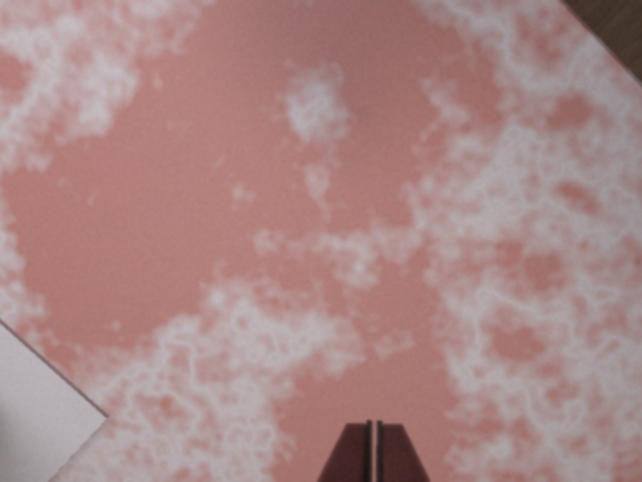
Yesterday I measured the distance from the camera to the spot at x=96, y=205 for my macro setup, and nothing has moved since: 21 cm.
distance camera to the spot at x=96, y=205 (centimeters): 21
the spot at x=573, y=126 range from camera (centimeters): 18
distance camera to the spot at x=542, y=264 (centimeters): 19
